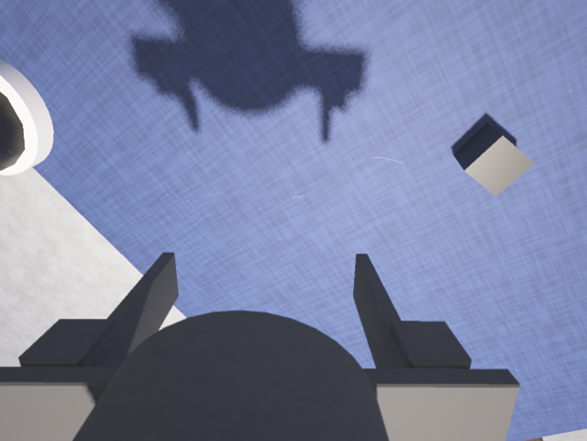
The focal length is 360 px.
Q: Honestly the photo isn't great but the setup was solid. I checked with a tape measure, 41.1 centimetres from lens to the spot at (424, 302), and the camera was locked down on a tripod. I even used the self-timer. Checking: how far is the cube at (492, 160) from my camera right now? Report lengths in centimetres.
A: approx. 28.3 centimetres
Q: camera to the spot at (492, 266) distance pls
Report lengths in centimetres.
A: approx. 37.5 centimetres
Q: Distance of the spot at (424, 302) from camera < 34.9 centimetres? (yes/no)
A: no
